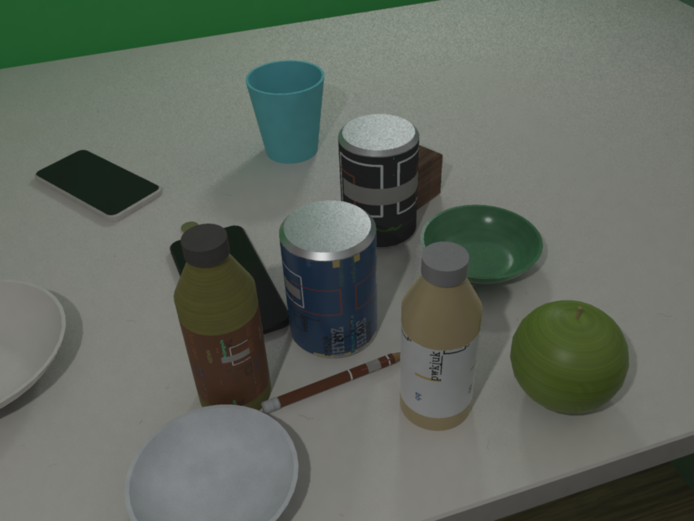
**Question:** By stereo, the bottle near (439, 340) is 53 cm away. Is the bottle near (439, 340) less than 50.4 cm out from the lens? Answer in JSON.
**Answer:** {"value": false}

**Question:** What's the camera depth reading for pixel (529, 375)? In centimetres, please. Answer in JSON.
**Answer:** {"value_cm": 57.5}

